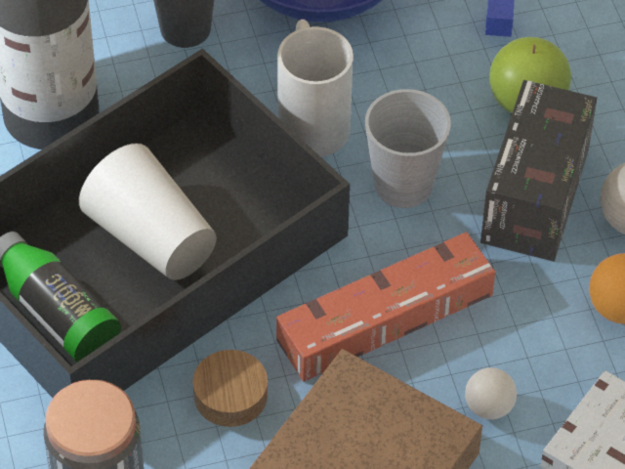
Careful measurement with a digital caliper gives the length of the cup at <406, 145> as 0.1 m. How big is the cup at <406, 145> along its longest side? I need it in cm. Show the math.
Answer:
Actual size = 10.0 cm (your figure)
Answer: 10.0 cm
